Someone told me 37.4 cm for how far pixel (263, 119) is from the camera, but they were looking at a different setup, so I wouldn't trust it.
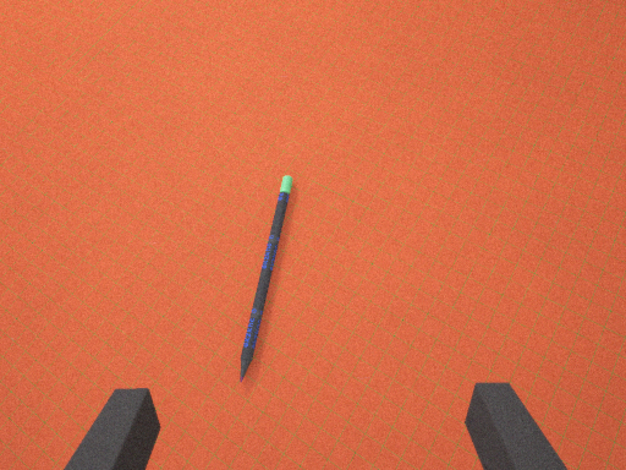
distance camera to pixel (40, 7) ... 39.9 cm
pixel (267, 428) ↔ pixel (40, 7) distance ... 46.9 cm
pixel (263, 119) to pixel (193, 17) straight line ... 14.7 cm
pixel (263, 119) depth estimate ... 31.5 cm
